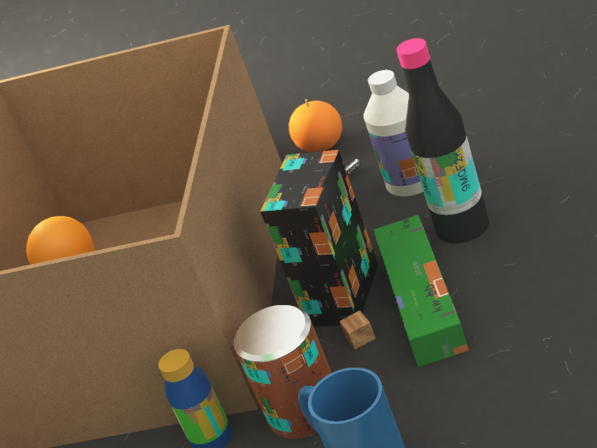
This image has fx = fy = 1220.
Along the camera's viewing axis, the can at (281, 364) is 109.5cm out.
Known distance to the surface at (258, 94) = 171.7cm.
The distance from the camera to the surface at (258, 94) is 171.7cm.
